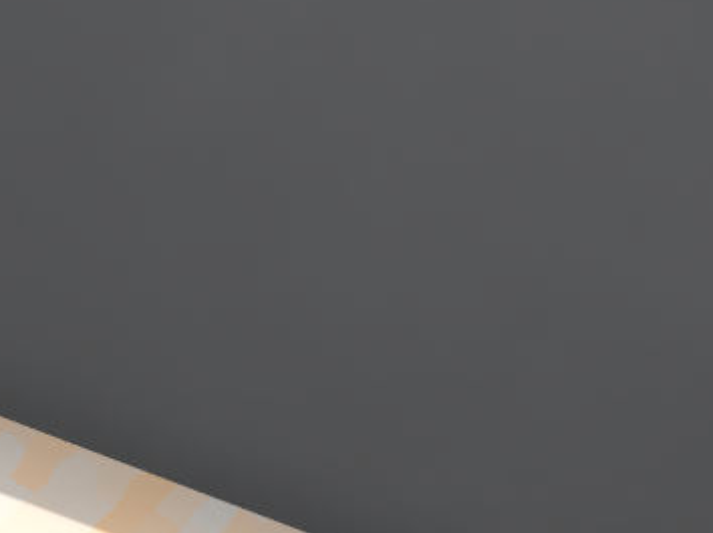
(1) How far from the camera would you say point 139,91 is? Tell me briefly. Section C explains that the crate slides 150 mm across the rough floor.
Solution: Depth: 203 mm.
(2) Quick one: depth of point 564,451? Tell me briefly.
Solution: Somewhere near 254 mm.
